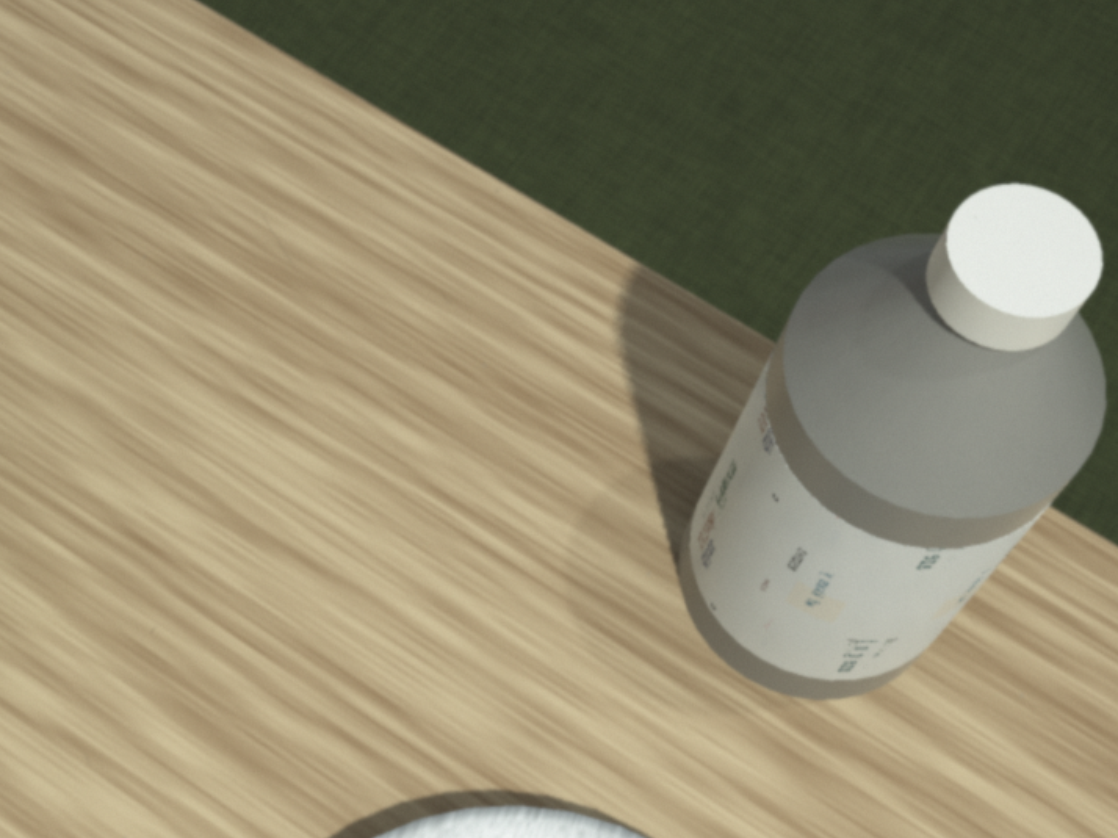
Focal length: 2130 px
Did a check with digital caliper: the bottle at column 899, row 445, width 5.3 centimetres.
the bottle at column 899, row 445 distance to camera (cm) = 34.4
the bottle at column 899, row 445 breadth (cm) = 5.3
